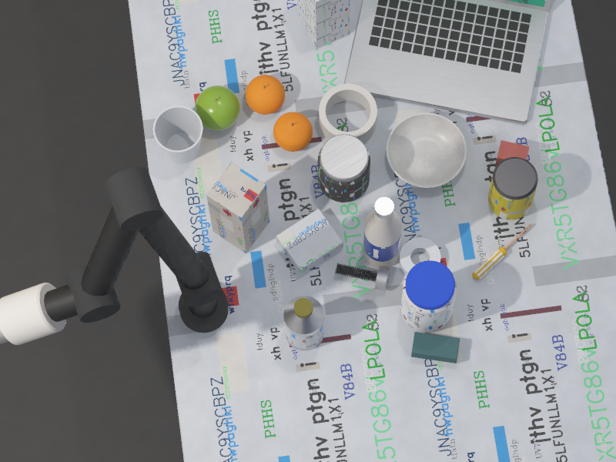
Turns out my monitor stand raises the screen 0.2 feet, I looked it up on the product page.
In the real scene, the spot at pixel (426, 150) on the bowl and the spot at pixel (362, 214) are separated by 0.5 feet, point to point.
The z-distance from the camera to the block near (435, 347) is 11.1 feet.
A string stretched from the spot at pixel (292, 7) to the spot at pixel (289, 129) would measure 0.8 feet.
